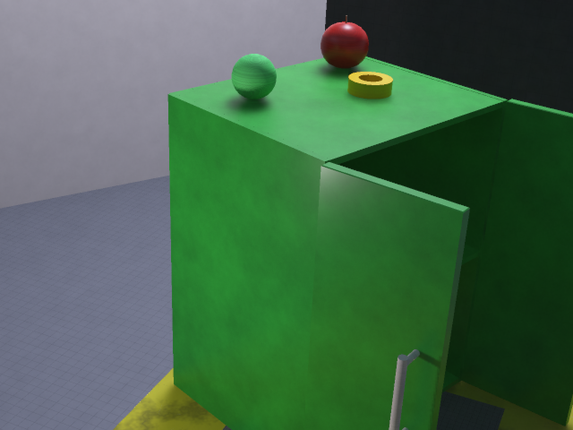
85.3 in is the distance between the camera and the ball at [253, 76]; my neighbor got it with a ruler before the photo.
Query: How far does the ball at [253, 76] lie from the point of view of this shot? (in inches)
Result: 85.3 in.
